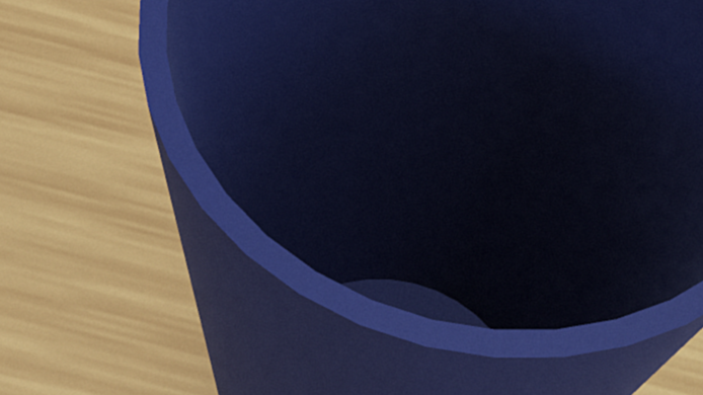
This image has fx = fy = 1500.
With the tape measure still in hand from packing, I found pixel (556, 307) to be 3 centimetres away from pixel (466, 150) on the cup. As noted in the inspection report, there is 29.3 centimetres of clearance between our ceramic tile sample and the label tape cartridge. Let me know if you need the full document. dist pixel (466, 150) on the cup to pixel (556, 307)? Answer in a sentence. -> Measured point to point, pixel (466, 150) on the cup and pixel (556, 307) are 3 centimetres apart.
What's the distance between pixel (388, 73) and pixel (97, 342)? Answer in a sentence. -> Taking depth into account, pixel (388, 73) and pixel (97, 342) are 7.7 centimetres apart.
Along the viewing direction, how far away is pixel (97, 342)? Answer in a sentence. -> The depth of pixel (97, 342) is 26.2 centimetres.
